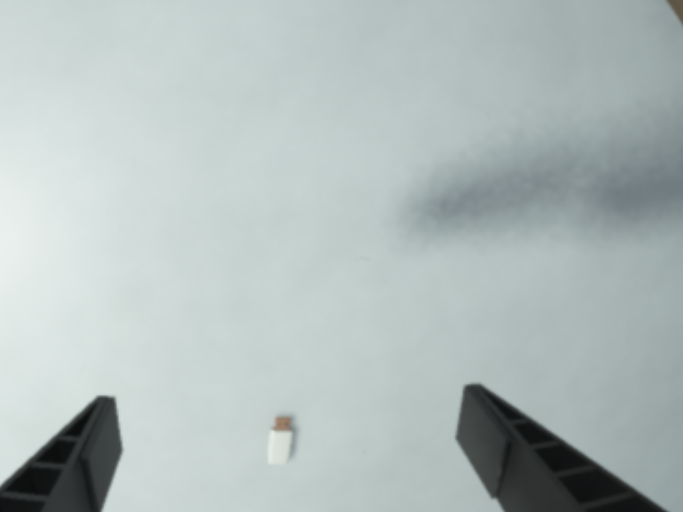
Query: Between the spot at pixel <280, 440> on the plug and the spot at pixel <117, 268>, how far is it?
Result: 124 millimeters
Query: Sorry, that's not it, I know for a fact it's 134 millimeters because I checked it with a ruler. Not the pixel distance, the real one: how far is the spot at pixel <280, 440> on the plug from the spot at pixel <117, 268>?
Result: 134 millimeters
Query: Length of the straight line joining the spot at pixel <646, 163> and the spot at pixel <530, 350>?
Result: 144 millimeters
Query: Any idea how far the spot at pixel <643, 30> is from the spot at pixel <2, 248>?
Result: 407 millimeters
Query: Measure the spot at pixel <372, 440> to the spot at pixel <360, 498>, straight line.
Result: 45 millimeters
